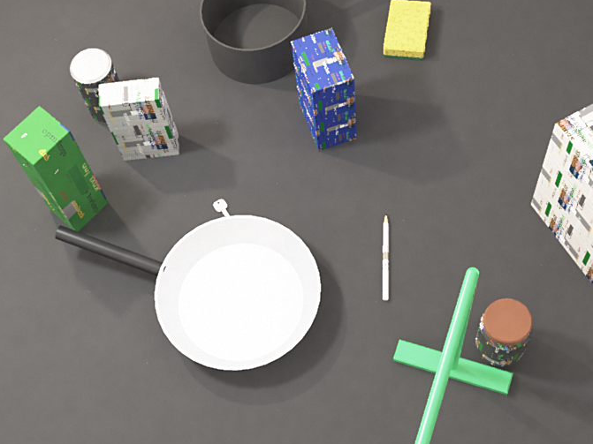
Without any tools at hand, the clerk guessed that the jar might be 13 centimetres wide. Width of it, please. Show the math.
Distance from the camera ≈ 128.7 cm
Opposite edges: (479, 324), (528, 340)
Apparent size = √((528 − 479)² + (340 − 324)²) = 52 px
Focal length ≈ 980 px
Real size = distance from the camera × apparent size ÷ focal length = 128.7 × 52 ÷ 980 = 6.8 cm
